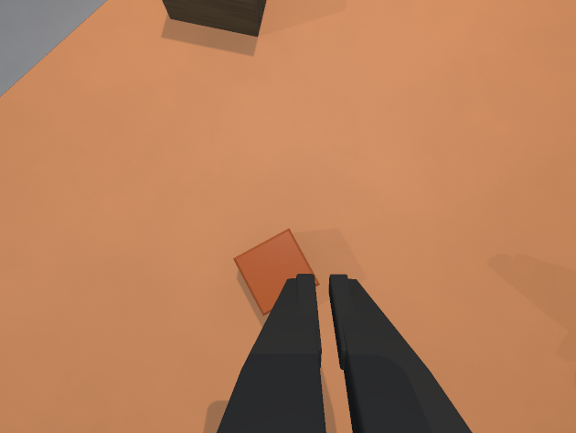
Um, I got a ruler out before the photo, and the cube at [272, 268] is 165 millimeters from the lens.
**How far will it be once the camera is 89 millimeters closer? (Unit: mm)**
76 millimeters

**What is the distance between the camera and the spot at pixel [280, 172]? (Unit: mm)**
201 millimeters

